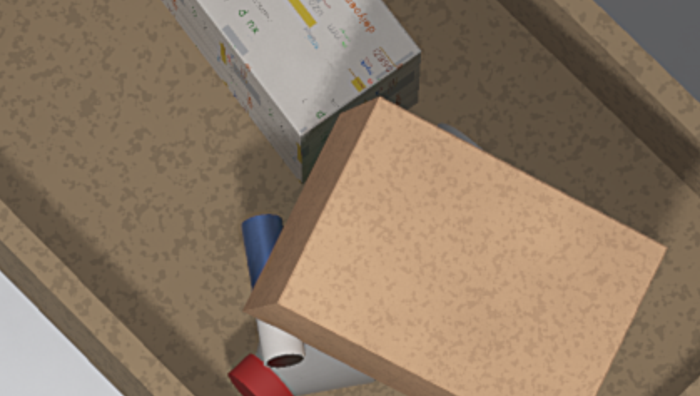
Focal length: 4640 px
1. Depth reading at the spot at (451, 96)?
6.9 ft
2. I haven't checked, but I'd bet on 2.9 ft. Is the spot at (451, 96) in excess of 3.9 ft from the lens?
yes
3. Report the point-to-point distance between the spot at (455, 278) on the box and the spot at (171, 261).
0.7 ft
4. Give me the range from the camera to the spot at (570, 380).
6.3 ft
